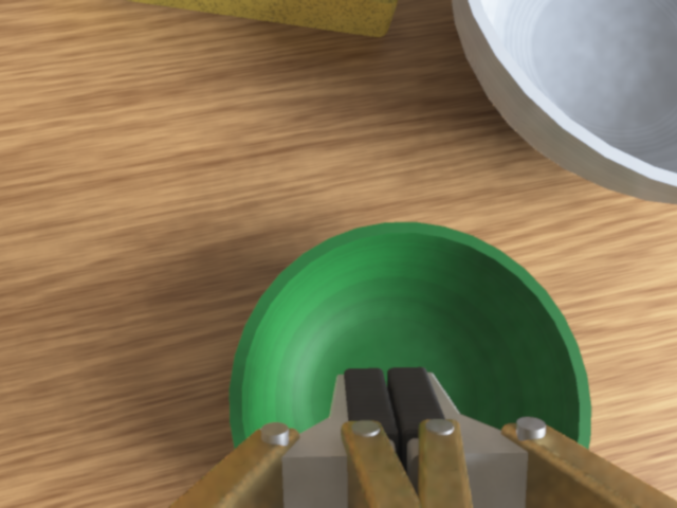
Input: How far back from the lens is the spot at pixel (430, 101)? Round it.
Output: About 0.21 metres
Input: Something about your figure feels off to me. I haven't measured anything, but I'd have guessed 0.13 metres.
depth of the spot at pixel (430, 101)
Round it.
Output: About 0.21 metres
